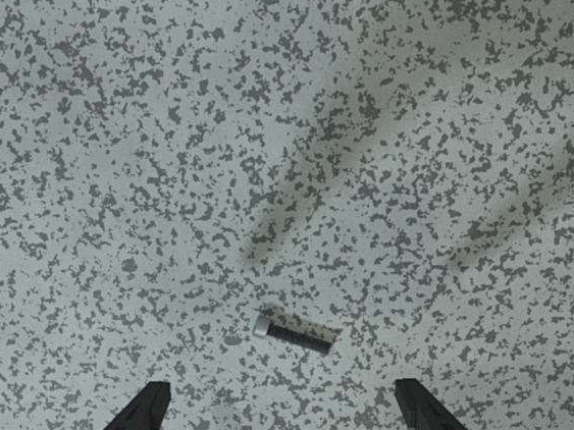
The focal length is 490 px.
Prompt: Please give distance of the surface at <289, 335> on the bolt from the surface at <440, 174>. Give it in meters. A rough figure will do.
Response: Estimated: 0.08m.

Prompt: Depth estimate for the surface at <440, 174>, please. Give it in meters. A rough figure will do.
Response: Around 0.17m.

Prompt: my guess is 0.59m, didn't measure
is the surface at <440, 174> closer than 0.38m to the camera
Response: yes

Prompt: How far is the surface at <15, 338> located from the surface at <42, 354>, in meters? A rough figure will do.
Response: Straight line: 0.01m.

